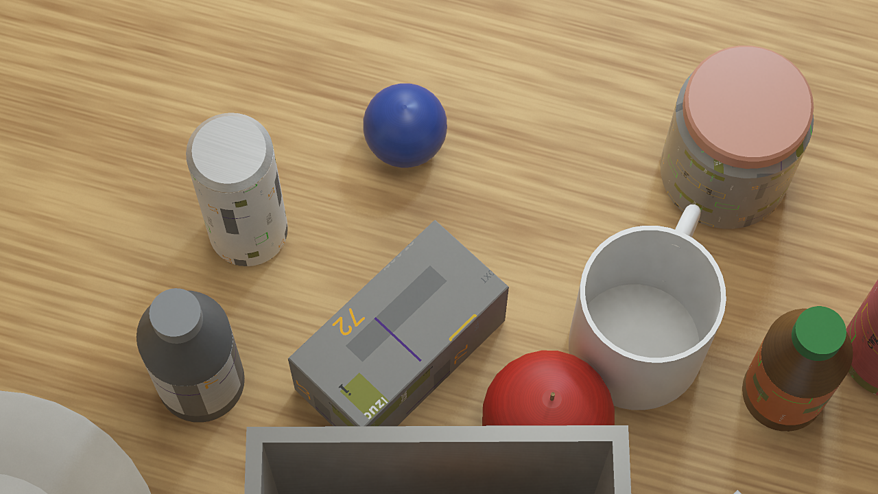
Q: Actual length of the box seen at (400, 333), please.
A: close to 14.1 centimetres
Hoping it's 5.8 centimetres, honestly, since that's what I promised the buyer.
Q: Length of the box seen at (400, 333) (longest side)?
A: I make the box seen at (400, 333) about 14.1 centimetres.
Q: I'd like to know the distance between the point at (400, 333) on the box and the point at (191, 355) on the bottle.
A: My estimate is 13.4 centimetres.
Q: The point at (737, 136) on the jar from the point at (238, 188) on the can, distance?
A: Close to 31.1 centimetres.
